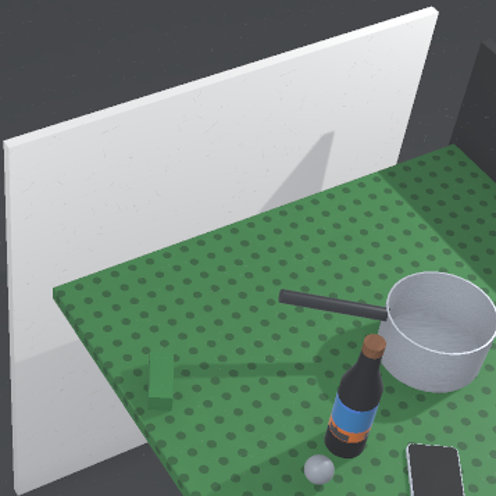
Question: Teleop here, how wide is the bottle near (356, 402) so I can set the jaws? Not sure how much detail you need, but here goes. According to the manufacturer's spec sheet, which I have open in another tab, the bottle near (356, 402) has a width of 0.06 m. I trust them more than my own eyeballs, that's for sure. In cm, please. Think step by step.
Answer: Physical size = 6.0 cm (your figure)
So the width is 6.0 cm.
